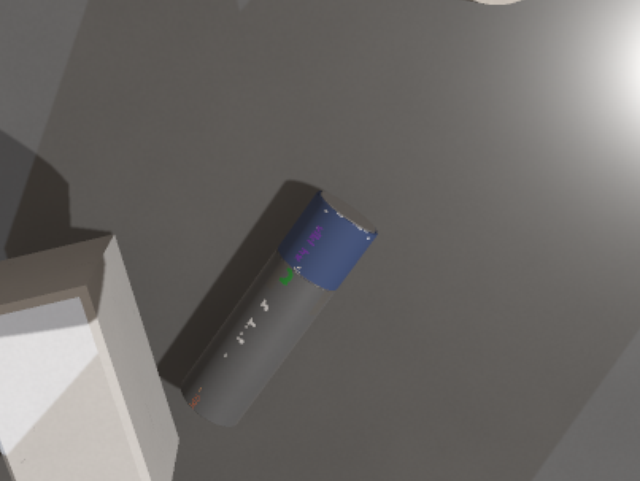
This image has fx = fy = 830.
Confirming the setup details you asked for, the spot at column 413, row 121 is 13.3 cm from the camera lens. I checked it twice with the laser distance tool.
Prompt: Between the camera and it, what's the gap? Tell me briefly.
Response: The camera is 13.3 cm from the spot at column 413, row 121.

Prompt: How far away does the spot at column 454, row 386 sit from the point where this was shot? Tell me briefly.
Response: That's 14.9 cm.

